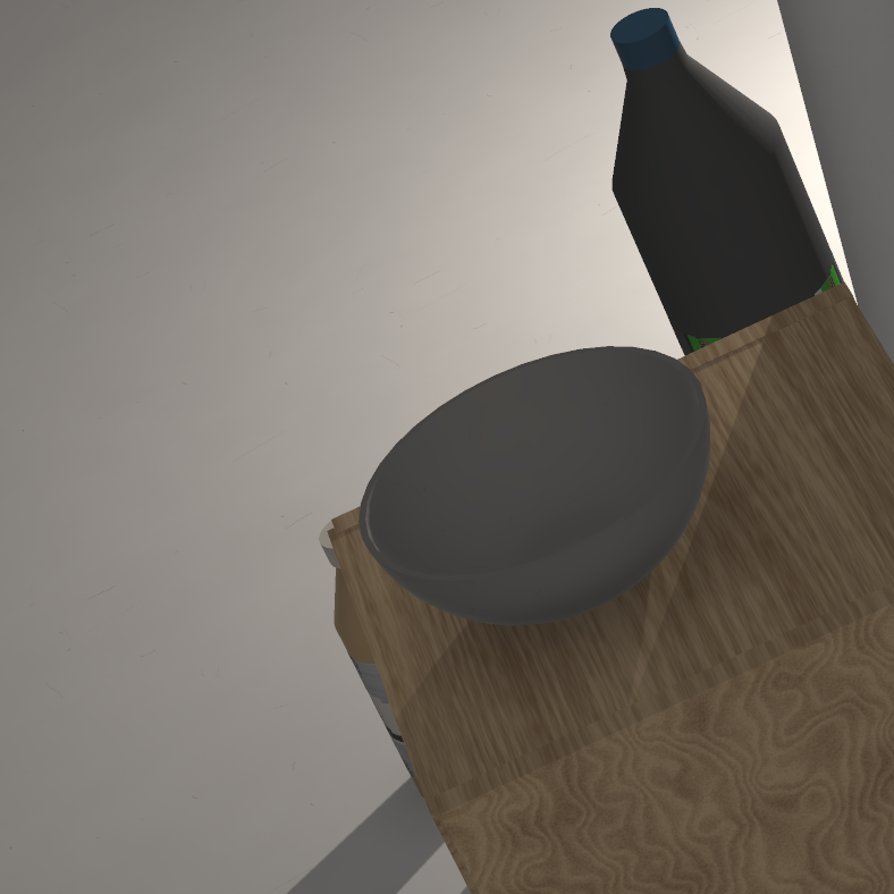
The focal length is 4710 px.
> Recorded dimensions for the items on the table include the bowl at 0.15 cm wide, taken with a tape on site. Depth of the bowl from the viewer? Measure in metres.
Approximately 2 meters.
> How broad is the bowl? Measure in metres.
0.15 cm can't be right. It looks like about 0.15 meters.
